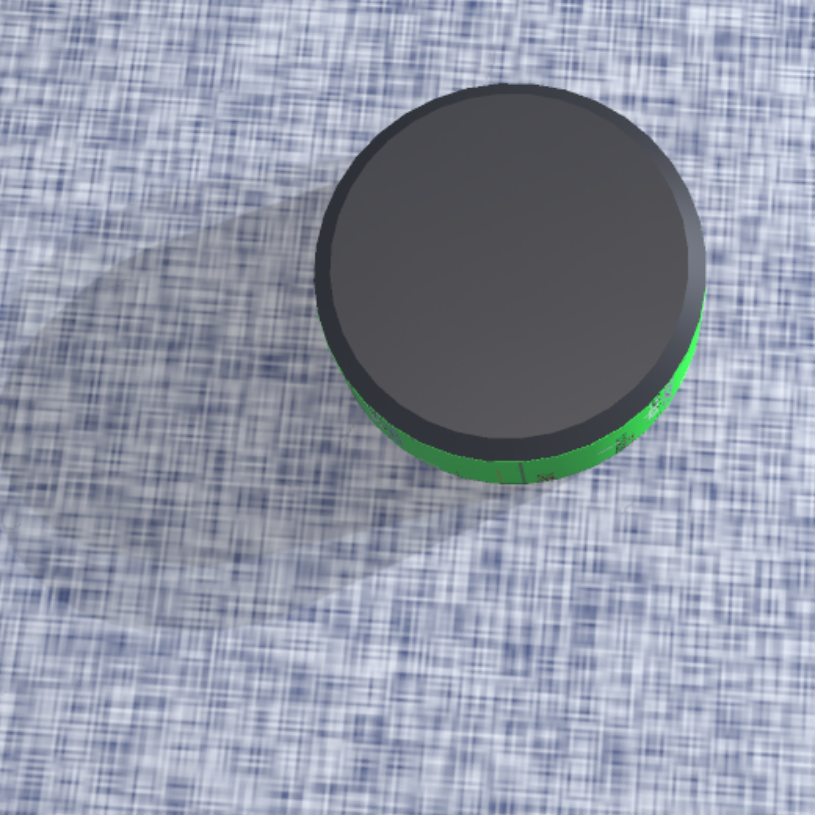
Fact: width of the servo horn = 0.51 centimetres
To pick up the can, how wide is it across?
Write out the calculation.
Distance ≈ 46.9 cm
Edges: (314, 283), (706, 283)
Size in the image = 706 - 314 = 392 px
Focal length ≈ 2180 px
Real size = distance · size in the image / focal length = 46.9 · 392 / 2180 = 8.4 cm
